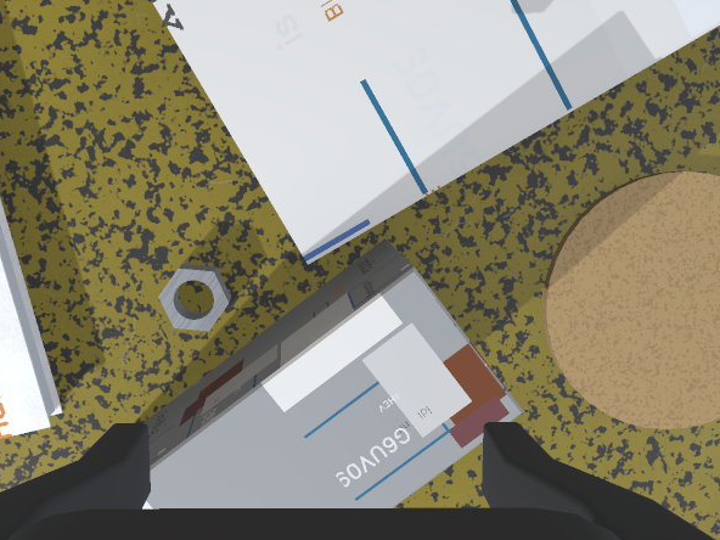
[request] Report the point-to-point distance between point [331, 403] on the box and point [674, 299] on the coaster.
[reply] About 0.13 m
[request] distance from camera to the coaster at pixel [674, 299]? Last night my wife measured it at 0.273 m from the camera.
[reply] 0.273 m
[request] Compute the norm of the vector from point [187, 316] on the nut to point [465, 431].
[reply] About 0.098 m
